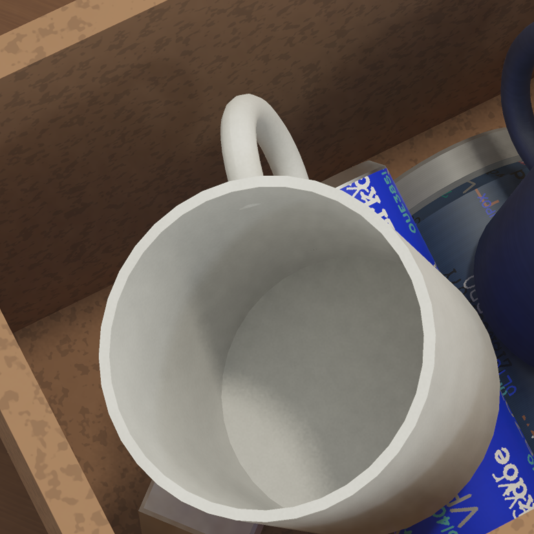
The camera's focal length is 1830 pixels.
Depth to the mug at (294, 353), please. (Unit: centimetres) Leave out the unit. 58.2
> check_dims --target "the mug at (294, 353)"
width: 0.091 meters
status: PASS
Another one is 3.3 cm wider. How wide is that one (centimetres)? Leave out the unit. 12.4
